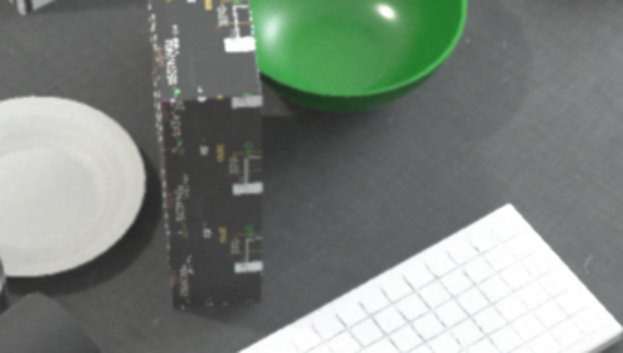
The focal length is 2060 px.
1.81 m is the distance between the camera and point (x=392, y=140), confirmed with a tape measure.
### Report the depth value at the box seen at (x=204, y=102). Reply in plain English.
That's 1.49 m.

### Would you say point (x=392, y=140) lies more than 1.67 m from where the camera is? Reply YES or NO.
YES

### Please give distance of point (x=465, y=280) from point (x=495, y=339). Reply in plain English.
Straight line: 0.06 m.

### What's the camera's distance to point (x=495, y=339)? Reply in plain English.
Depth: 1.66 m.

